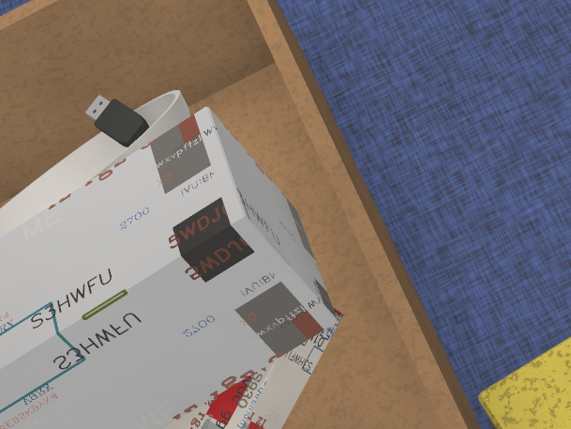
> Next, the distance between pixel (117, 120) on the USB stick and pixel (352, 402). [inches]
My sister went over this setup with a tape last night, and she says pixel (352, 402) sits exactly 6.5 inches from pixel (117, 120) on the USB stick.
6.5 inches.
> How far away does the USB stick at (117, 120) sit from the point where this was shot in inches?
Around 40 inches.
